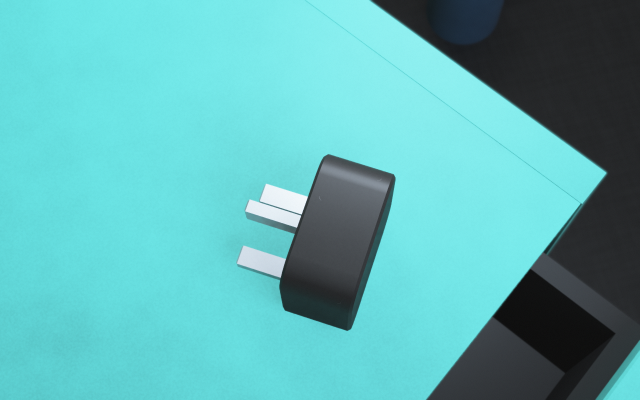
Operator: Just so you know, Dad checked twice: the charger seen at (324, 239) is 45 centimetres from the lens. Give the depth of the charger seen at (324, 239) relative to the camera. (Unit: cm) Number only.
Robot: 45
